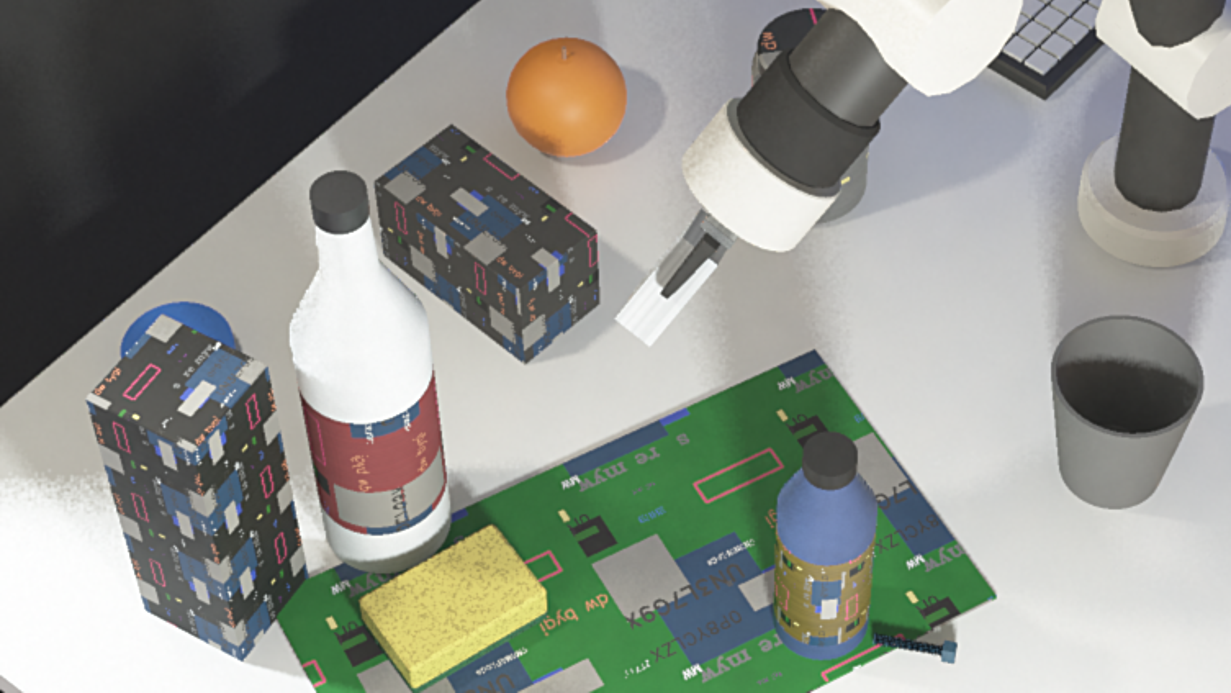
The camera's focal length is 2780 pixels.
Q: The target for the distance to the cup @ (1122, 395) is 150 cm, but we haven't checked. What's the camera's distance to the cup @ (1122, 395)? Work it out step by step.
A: Actual size: about 8.9 cm
Edges: (1051, 377), (1180, 441)
Size in the image = sqrt((1180 - 1051)^2 + (441 - 377)^2) = 144 px
Distance = focal length * actual size / size in the image = 2780 * 8.9 / 144 = 171.8 cm
